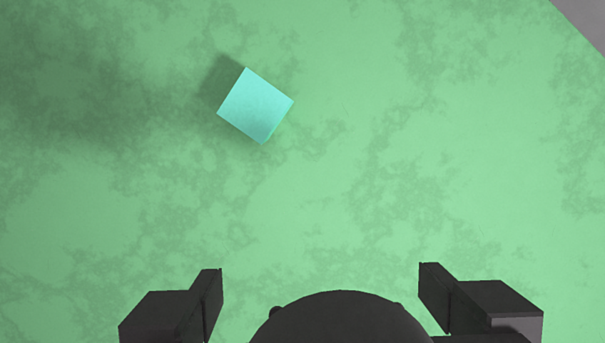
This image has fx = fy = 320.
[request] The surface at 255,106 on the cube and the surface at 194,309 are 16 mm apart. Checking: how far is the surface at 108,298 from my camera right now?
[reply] 32.3cm.
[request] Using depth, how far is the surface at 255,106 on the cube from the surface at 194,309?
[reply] I think there's been a mix-up: it looks like 16.5cm, not 16 mm.
